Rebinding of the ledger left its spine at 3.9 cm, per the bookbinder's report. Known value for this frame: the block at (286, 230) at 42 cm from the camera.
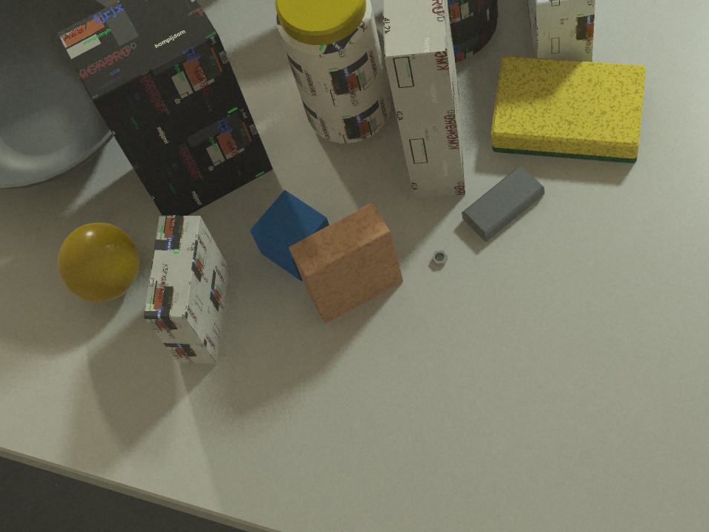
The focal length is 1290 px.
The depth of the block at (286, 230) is 42 cm.
